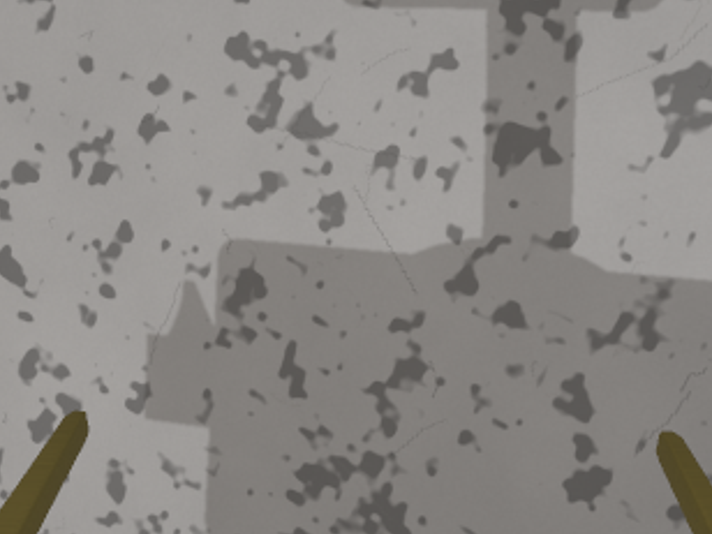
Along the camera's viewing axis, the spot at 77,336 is 17 cm out.
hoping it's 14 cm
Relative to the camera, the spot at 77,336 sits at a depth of 17 cm.
